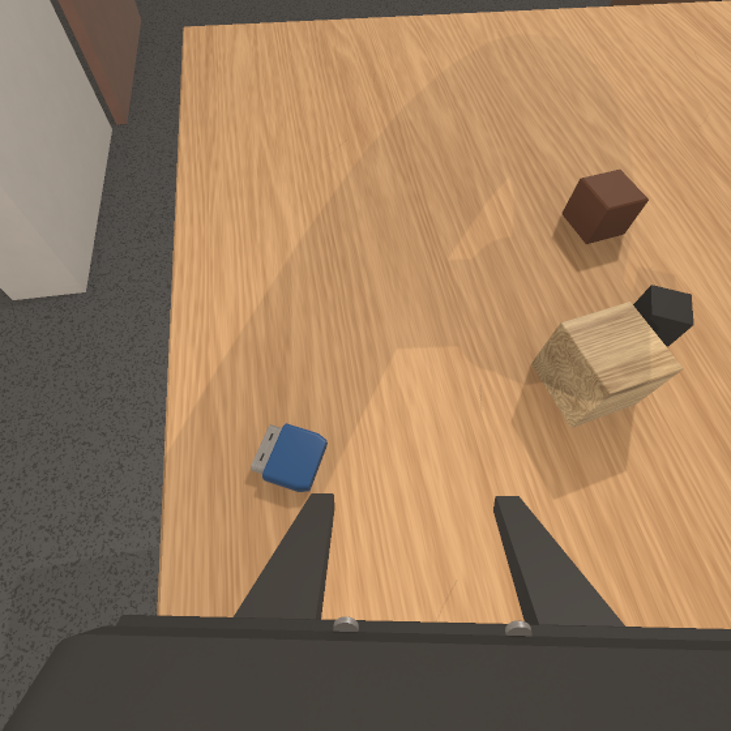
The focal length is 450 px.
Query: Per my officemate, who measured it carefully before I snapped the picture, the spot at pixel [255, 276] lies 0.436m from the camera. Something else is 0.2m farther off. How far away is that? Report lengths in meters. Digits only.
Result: 0.636
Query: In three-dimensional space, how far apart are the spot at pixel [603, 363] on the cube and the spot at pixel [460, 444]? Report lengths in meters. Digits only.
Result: 0.121
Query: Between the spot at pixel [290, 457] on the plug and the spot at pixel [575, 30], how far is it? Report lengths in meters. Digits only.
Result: 0.795
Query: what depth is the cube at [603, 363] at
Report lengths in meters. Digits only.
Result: 0.324
